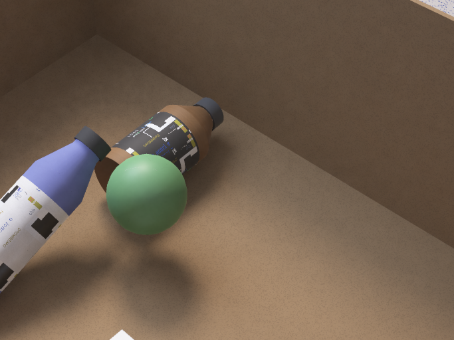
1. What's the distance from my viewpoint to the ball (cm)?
69.9 centimeters.
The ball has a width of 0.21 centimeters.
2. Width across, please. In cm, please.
I think there's been a mix-up: it looks like 6.5 centimeters, not 0.21 centimeters.
